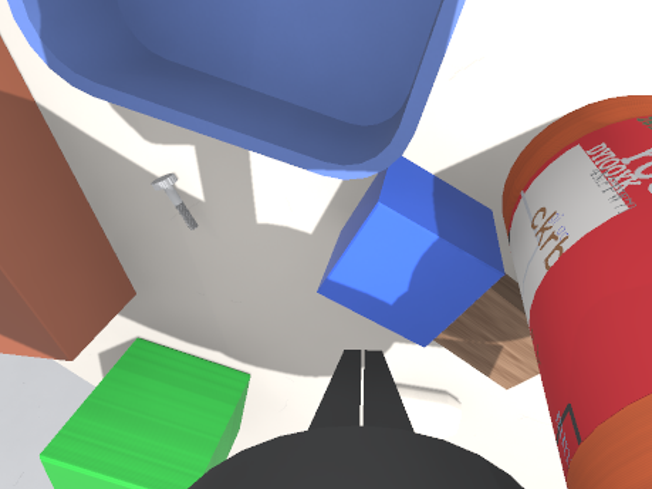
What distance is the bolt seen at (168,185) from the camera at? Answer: Roughly 12.3 cm.
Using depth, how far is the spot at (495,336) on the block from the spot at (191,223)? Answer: I'd say 10.4 cm.
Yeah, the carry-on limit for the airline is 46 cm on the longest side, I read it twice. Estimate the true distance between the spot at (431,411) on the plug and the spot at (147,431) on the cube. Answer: That's roughly 11 cm.
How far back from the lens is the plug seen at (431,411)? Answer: The camera is 15.3 cm from the plug seen at (431,411).
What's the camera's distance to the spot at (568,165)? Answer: That's 7.2 cm.
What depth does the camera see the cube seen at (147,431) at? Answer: I'd say 15.7 cm.
